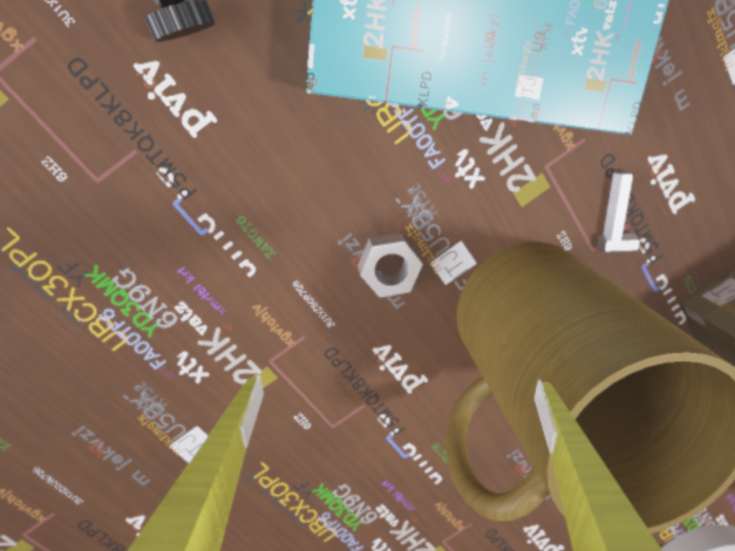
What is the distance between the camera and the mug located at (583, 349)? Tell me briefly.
7 inches, roughly.
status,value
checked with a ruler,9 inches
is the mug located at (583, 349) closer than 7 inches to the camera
Nope.
